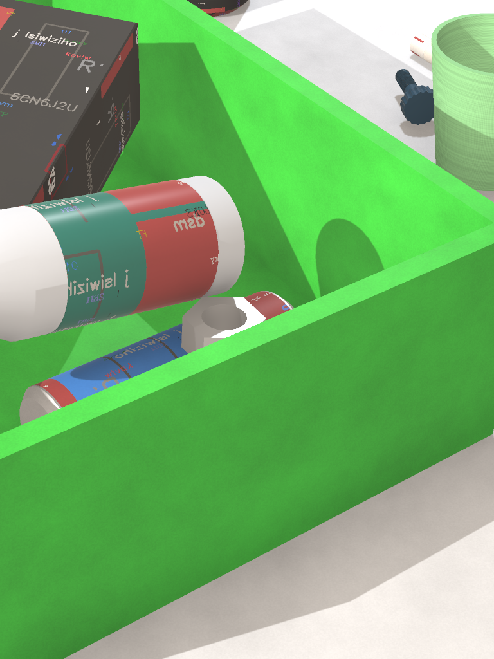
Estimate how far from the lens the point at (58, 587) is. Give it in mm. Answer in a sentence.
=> The camera sees the point at (58, 587) at a depth of 568 millimeters.
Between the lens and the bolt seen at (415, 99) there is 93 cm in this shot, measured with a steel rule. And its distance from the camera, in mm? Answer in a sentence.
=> The camera sees the bolt seen at (415, 99) at a depth of 930 millimeters.
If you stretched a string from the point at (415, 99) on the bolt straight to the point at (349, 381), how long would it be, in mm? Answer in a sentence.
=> A straight line from the point at (415, 99) on the bolt to the point at (349, 381) would be 361 millimeters long.
